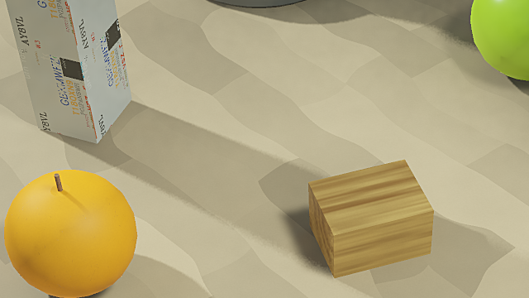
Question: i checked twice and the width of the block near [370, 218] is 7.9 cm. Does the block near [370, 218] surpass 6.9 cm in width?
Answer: Yes

